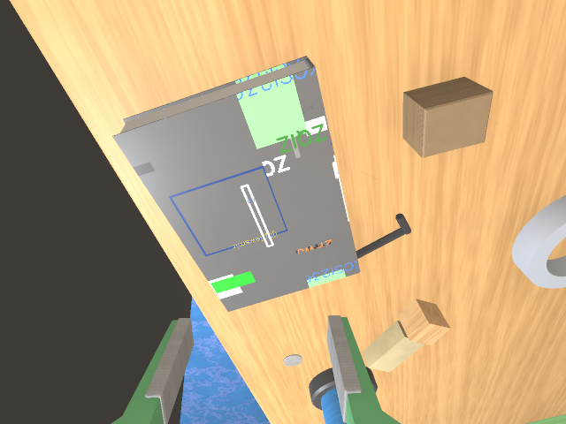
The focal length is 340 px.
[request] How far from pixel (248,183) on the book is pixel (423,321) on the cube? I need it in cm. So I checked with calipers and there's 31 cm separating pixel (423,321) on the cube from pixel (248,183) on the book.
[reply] 31 cm, going by the figure you gave.
